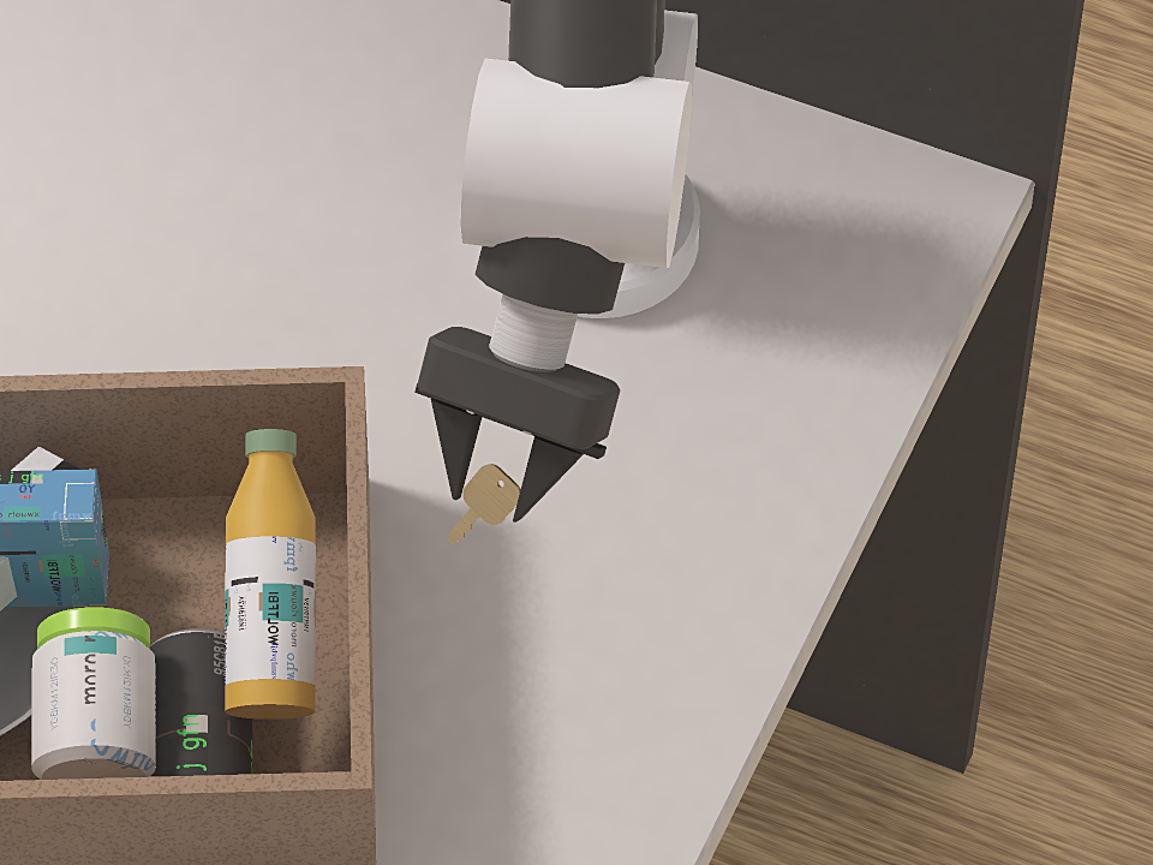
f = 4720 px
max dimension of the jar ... 10 centimetres.
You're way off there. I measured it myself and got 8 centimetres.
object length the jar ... 8 centimetres.
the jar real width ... 6 centimetres.
